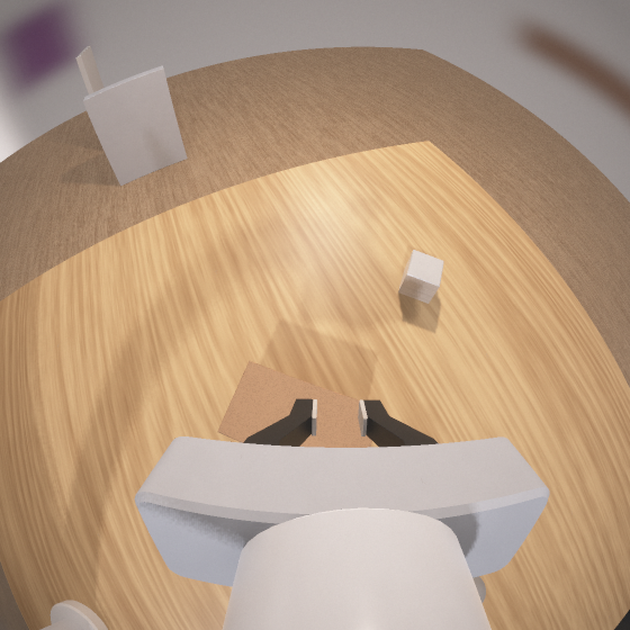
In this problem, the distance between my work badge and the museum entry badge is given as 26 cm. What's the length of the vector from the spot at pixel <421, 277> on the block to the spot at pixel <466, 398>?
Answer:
About 15.4 cm.
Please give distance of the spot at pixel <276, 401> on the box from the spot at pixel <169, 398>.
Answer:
About 15.9 cm.
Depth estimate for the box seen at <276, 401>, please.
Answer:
About 23.6 cm.
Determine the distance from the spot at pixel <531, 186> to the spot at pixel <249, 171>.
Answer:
About 223.8 cm.
